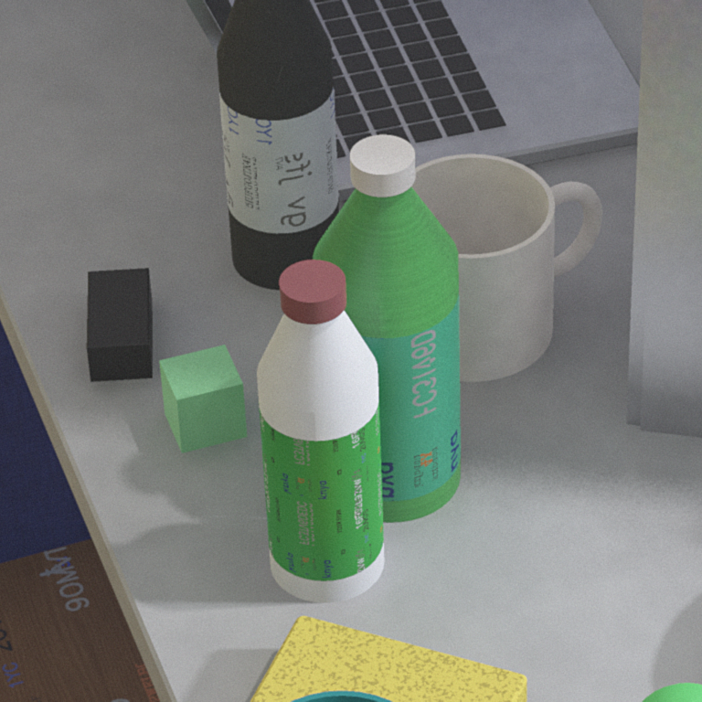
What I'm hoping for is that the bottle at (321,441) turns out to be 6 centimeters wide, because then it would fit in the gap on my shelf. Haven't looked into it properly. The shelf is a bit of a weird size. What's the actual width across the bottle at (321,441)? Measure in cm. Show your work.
Depth ≈ 138.5 cm
Endpoints: (260, 434), (380, 427)
Apparent span = sqrt((380 - 260)^2 + (434 - 427)^2) = 120 px
Focal length ≈ 2970 px
True span = depth * apparent span / focal length = 138.5 * 120 / 2970 = 5.6 cm
